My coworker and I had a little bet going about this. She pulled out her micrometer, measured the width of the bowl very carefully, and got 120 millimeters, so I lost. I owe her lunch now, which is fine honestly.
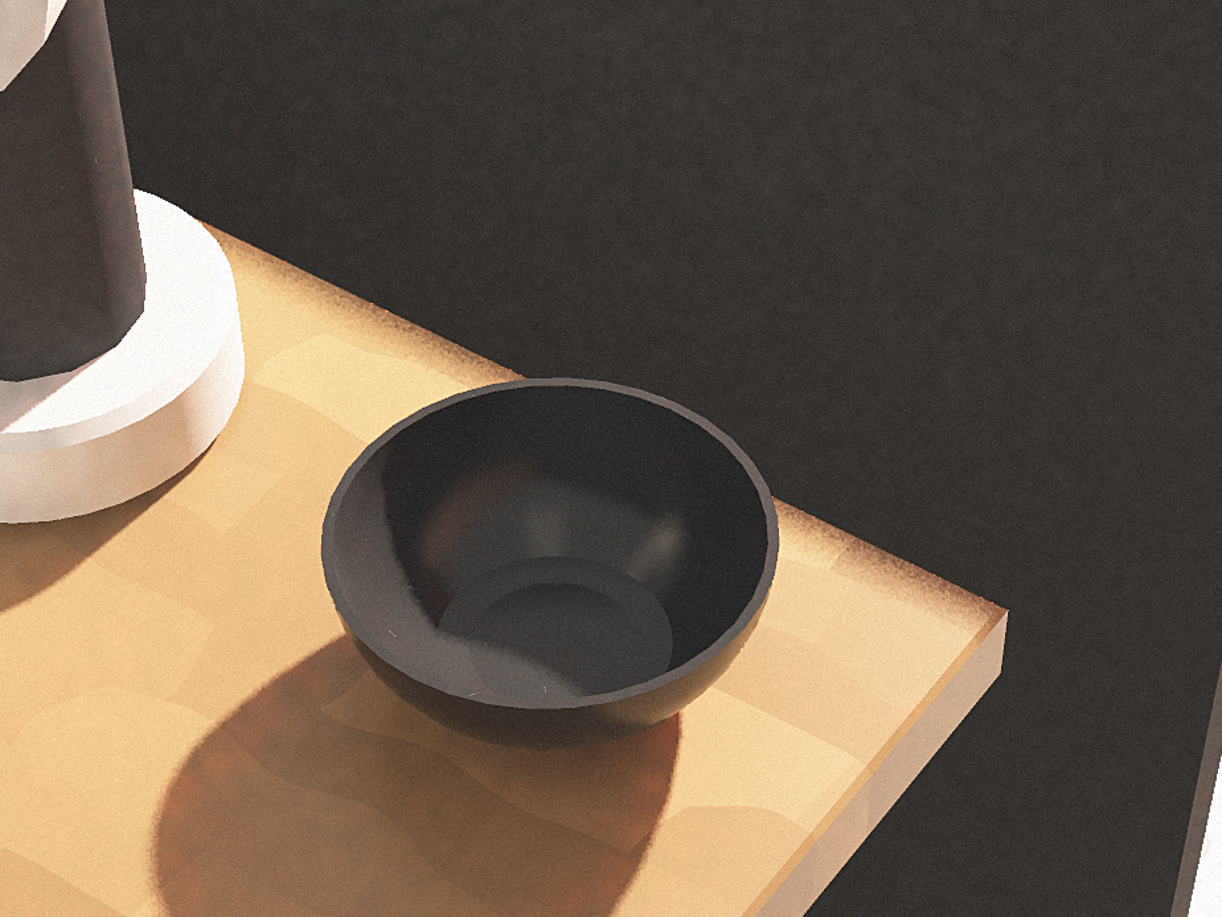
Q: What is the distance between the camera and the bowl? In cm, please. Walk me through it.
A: True span ≈ 12.0 cm (given)
Opposite edges: (323, 564), (775, 564)
Apparent span = 775 - 323 = 452 px
Focal length ≈ 3030 px
Distance = focal length · true span / apparent span = 3030 · 12.0 / 452 = 80.4 cm
